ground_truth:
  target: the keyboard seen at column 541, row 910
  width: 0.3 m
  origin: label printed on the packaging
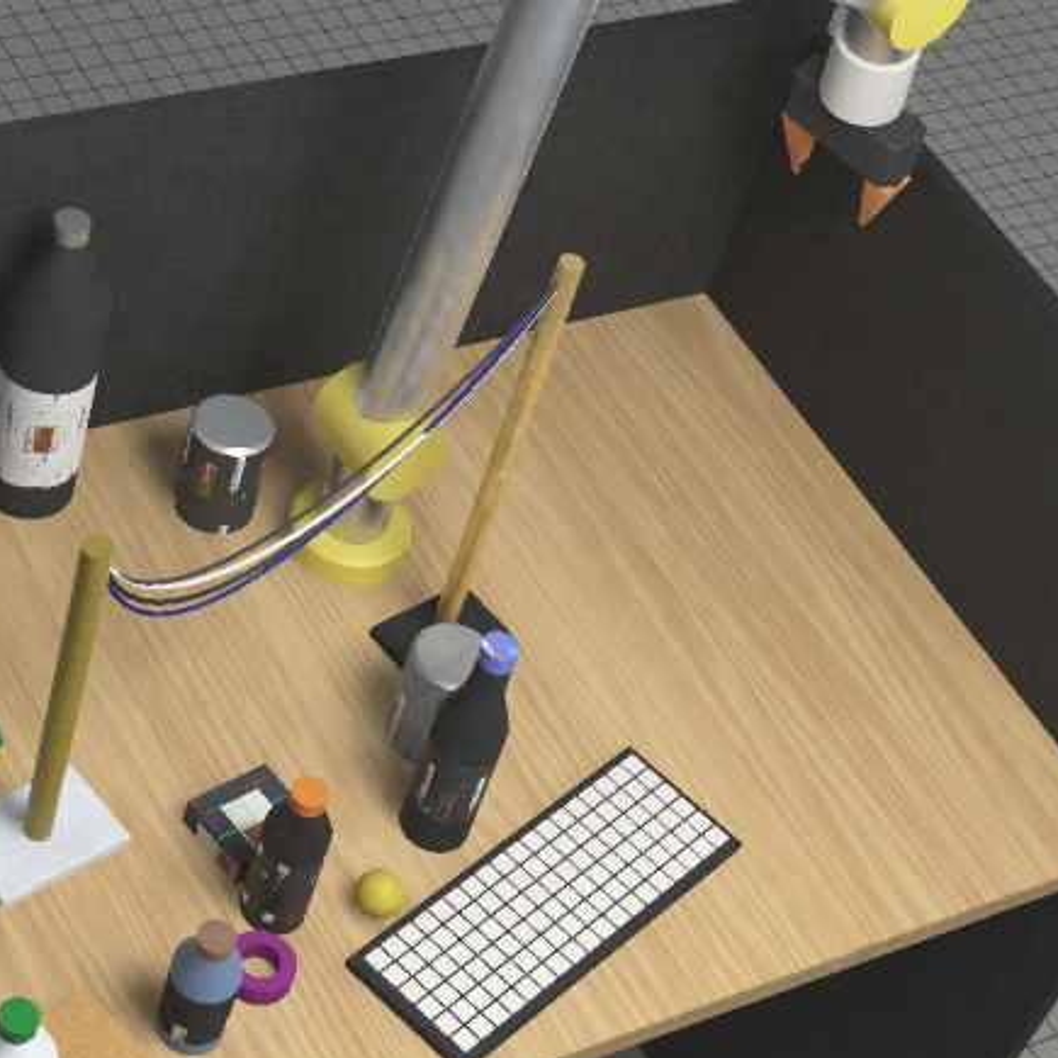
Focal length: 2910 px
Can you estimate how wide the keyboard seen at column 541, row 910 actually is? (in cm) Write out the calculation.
True size ≈ 30.0 cm (given)
Answer: 30.0 cm
